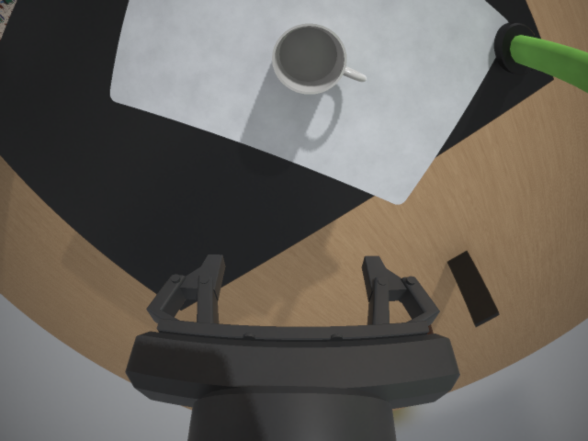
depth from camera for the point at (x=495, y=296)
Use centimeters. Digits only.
194
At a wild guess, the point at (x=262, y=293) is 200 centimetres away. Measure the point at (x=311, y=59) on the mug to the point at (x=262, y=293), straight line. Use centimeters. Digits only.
171.2
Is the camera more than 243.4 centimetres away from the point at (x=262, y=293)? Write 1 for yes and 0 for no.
0
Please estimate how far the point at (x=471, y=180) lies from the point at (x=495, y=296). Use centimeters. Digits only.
125
